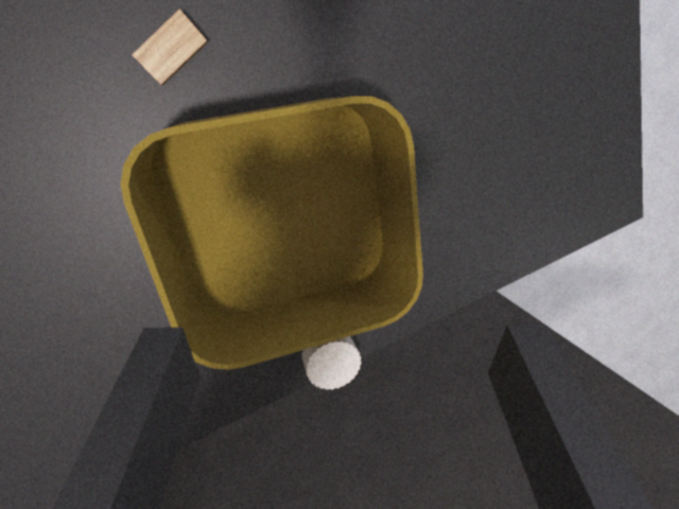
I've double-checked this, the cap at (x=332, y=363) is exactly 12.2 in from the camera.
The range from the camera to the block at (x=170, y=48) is 8.6 in.
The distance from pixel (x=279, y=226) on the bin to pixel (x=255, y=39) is 4.7 in.
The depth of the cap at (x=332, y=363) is 12.2 in.
